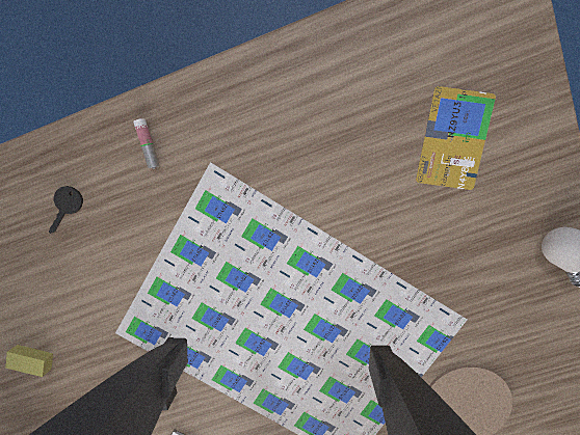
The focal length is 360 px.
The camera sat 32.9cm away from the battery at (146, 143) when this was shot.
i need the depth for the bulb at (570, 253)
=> 30.1cm.
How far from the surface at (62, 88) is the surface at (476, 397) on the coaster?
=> 112.6cm.
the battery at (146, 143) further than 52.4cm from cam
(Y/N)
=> N.
